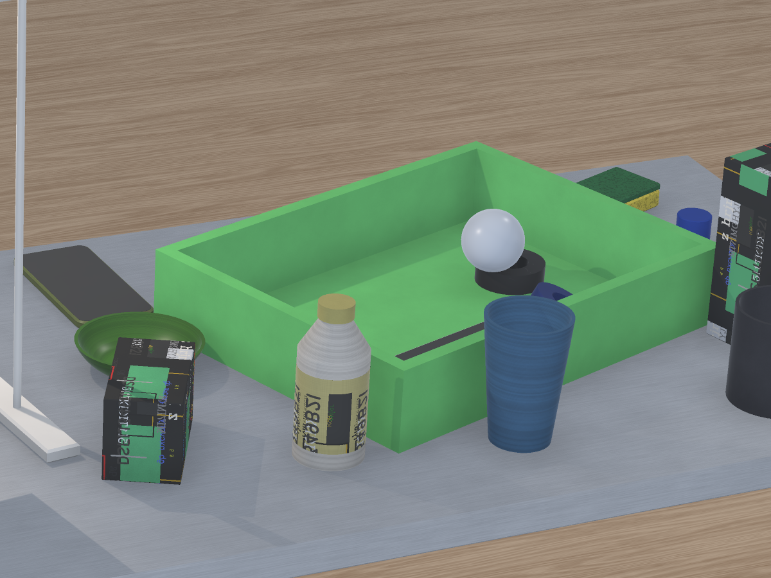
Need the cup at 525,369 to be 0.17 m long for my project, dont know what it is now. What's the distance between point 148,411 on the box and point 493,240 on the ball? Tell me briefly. Close to 0.46 m.
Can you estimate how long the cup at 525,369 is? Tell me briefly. Roughly 0.13 m.
